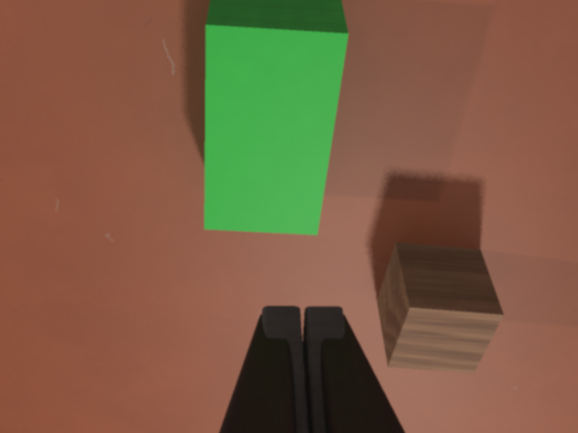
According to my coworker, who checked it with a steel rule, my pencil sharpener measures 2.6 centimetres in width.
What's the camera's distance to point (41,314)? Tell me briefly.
Estimated at 34.8 centimetres.
